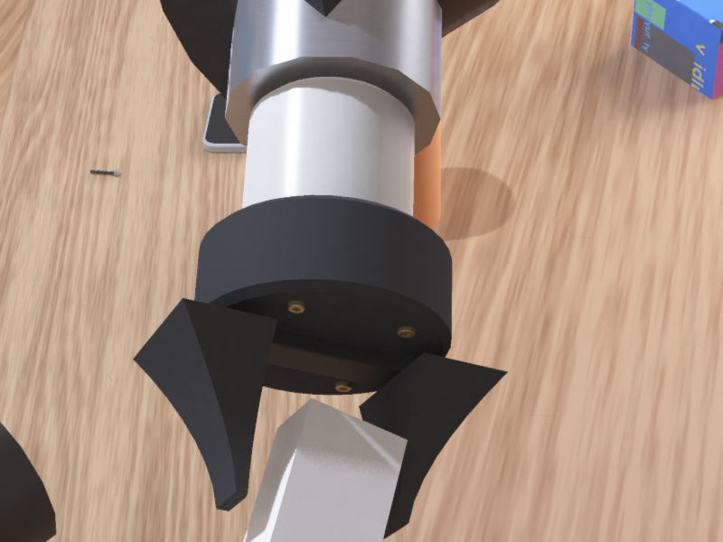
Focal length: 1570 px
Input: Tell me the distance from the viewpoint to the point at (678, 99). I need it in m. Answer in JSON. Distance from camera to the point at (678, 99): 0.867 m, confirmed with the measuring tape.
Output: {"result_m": 0.867}
